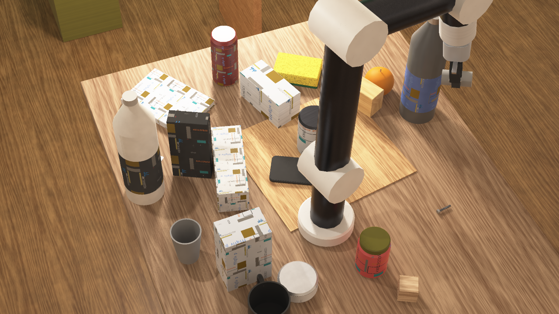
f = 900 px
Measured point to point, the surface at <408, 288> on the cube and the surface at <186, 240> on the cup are 48 cm apart.
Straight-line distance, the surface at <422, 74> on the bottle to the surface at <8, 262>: 164 cm.
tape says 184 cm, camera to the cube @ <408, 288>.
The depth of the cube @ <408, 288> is 184 cm.
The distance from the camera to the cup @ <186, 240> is 192 cm.
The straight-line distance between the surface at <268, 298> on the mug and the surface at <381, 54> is 79 cm.
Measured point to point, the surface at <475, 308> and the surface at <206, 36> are 212 cm apart.
